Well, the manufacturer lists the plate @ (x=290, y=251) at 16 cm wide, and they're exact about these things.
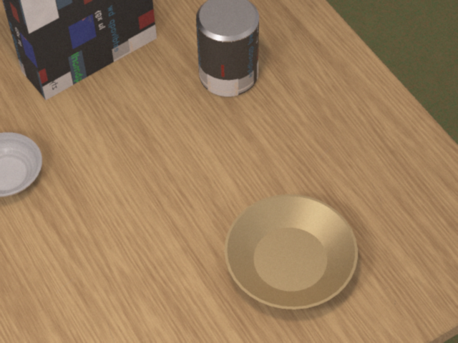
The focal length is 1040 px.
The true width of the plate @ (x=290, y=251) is 16 cm.
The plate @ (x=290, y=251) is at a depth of 127.9 cm.
